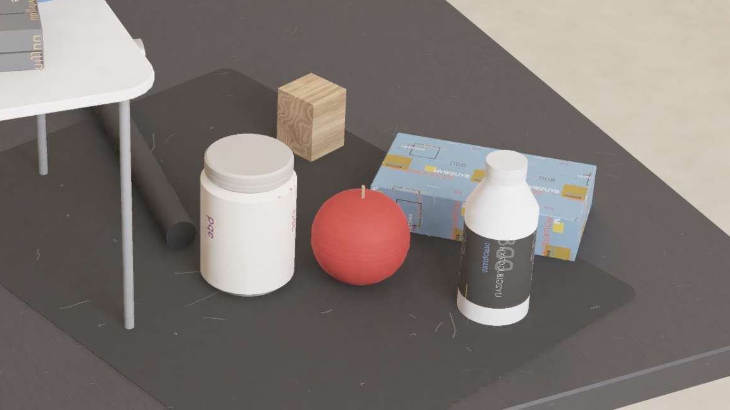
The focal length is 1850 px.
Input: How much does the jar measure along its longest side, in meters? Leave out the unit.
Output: 0.12
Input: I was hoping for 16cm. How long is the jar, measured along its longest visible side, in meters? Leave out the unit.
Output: 0.12
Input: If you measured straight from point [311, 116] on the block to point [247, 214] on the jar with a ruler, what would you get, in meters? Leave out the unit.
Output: 0.22
